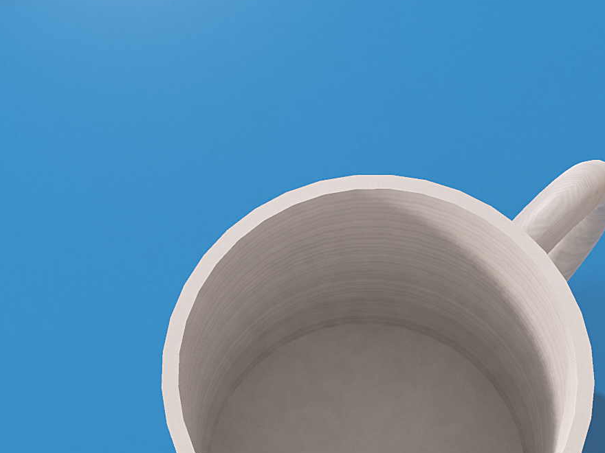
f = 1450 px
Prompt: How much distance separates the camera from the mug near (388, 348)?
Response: The camera sees the mug near (388, 348) at a depth of 34.2cm.

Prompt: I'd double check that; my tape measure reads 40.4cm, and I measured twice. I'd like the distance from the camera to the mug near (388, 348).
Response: Relative to the camera, the mug near (388, 348) sits at a depth of 40.4cm.

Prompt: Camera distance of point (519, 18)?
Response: The range from the camera to point (519, 18) is 45.4cm.

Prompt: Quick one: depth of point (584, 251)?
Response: In camera coordinates, point (584, 251) has a depth of 38.1cm.

